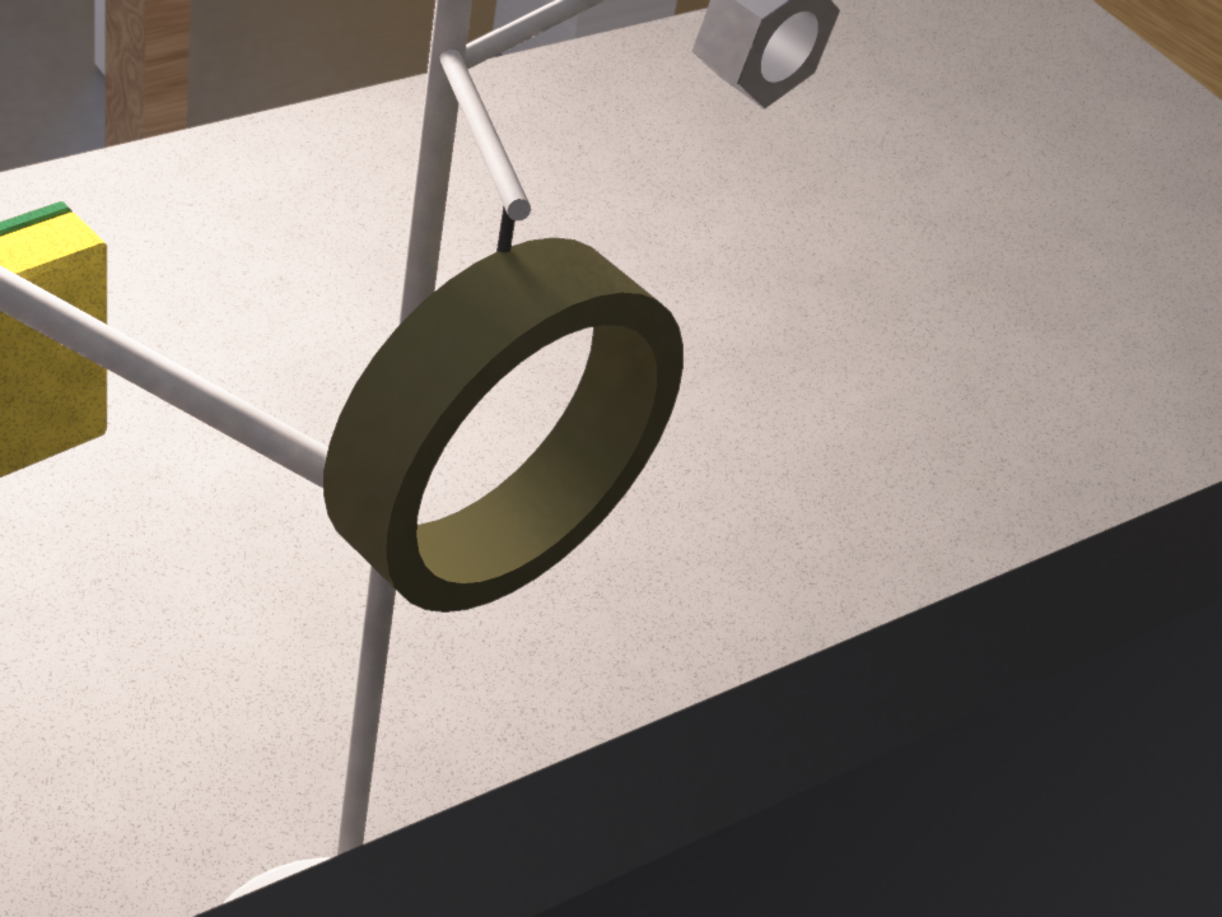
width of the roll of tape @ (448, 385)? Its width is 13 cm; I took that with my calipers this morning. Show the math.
True size ≈ 13.0 cm, as given
No estimate is needed, so the answer is 13.0 cm.
